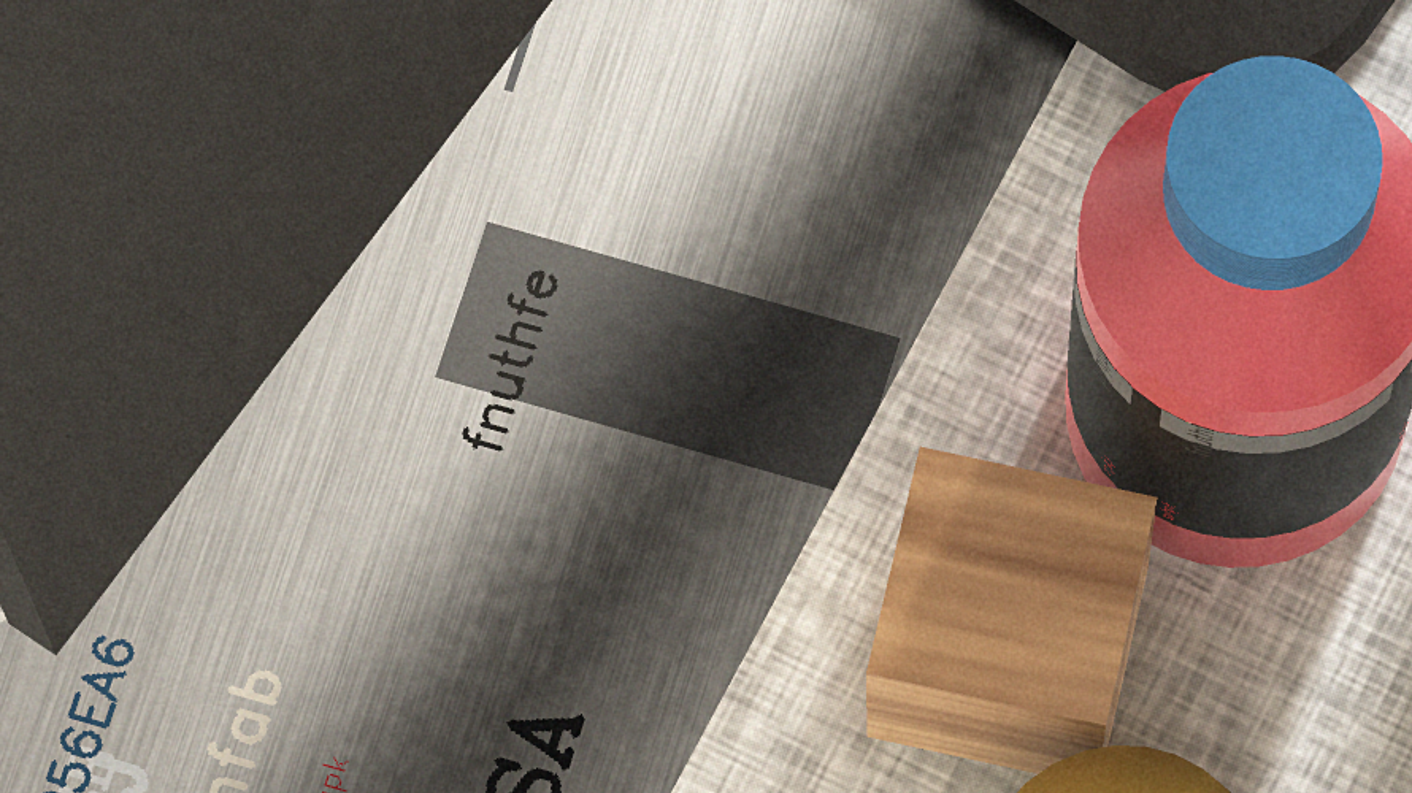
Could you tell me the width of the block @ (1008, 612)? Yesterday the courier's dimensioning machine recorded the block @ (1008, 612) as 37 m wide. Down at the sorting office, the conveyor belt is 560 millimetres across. Roughly 37 millimetres. The 37 m figure must have the wrong number or unit.
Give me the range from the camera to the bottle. About 920 millimetres.
